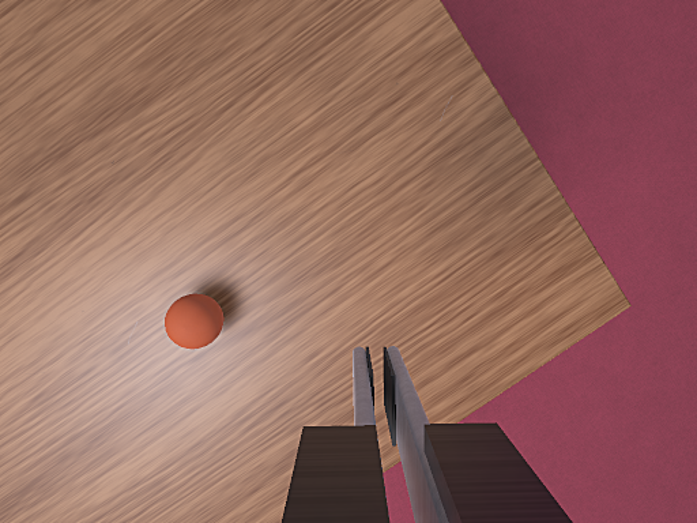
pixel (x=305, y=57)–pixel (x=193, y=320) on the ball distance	204 millimeters
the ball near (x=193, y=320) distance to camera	253 millimeters
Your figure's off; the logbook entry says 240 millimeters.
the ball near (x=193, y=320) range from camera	240 millimeters
